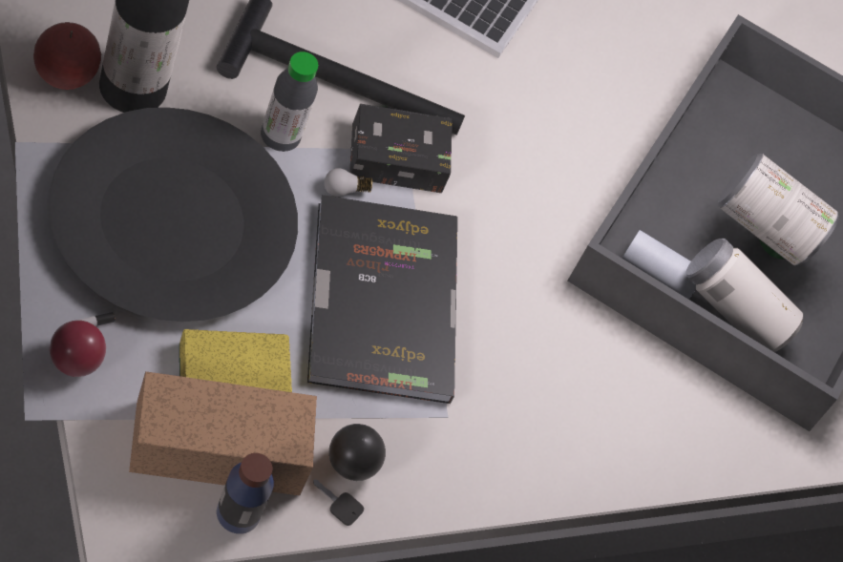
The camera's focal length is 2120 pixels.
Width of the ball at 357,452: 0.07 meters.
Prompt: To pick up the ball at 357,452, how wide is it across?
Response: 0.07 meters

